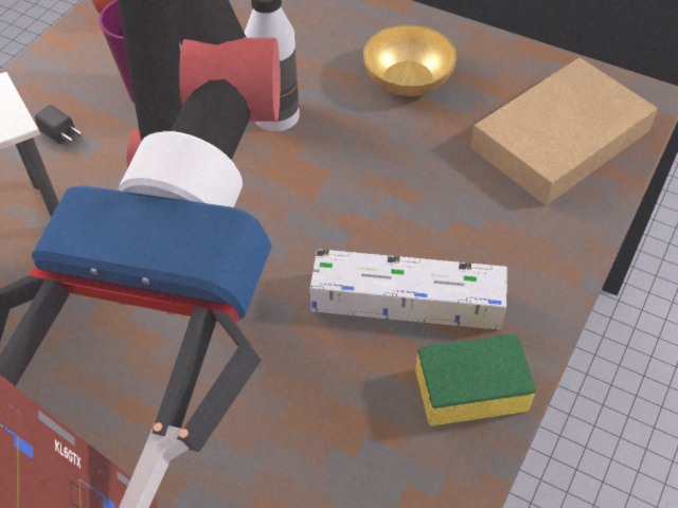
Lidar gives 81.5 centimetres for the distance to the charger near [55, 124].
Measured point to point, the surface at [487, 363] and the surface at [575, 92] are 31.3 centimetres apart.
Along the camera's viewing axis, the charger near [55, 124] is 81.5 centimetres out.
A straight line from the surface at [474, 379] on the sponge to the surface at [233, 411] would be 17.9 centimetres long.
